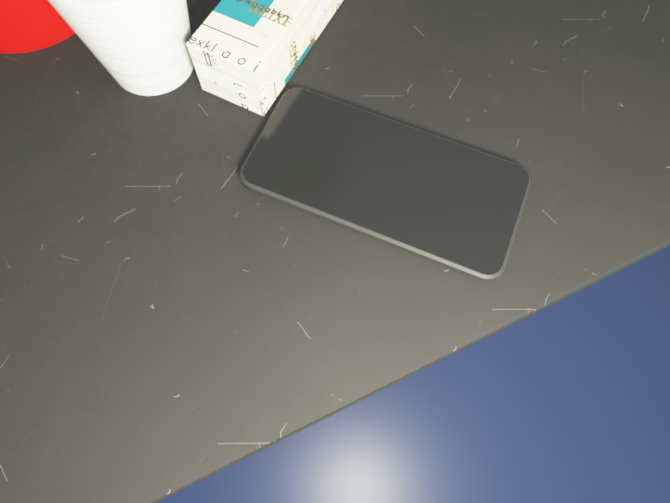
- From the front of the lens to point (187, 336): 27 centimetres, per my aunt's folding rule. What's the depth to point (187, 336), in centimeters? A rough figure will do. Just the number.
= 27
